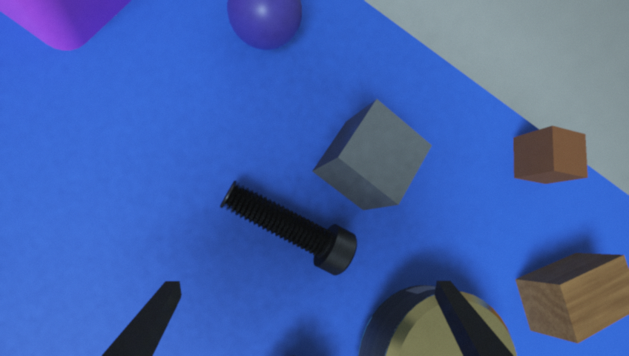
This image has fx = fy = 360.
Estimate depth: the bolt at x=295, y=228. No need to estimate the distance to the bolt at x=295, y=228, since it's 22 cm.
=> The camera is 22 cm from the bolt at x=295, y=228.
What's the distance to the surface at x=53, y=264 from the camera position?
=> Depth: 19.5 cm.
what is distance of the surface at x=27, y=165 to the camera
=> 19.8 cm from the camera.
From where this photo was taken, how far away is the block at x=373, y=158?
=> 21.6 cm.
